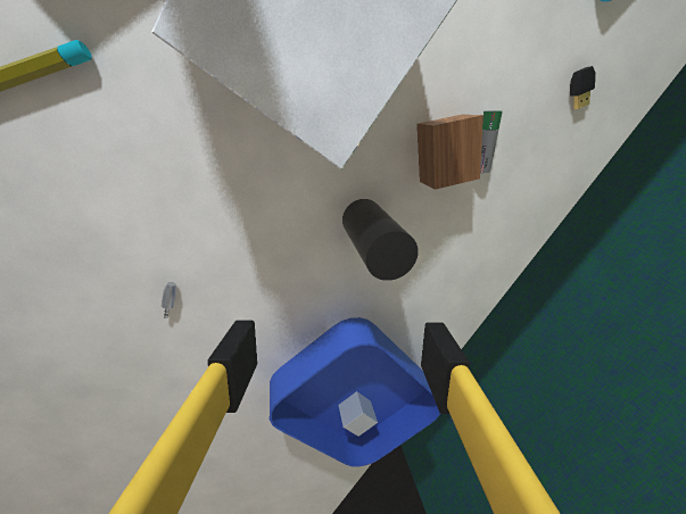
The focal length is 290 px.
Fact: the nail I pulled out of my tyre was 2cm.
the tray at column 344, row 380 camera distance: 36cm
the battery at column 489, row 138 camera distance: 25cm
